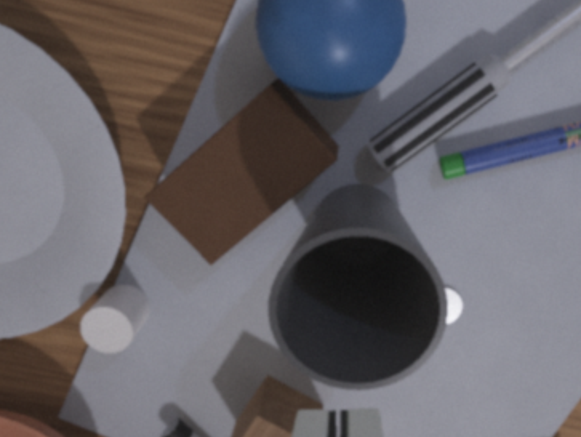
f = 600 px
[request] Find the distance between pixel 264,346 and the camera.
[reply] Somewhere near 336 mm.
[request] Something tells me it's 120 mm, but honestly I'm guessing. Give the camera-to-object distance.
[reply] Looks like 336 mm.
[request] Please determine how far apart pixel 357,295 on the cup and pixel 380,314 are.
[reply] 22 mm
